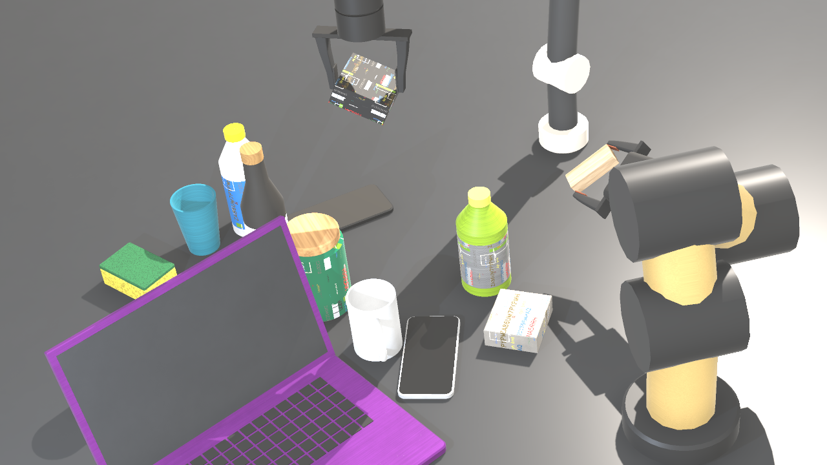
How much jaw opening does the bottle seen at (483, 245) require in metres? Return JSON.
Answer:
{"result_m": 0.07}
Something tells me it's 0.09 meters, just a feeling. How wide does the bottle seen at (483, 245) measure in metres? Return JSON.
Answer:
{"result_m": 0.07}
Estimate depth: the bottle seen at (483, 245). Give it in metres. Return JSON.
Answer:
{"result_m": 1.93}
